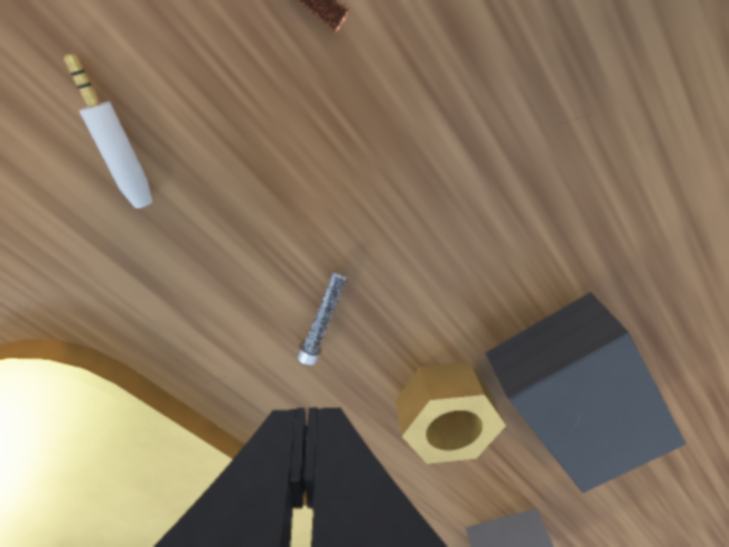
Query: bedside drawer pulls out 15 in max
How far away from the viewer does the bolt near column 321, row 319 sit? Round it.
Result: 7 in.
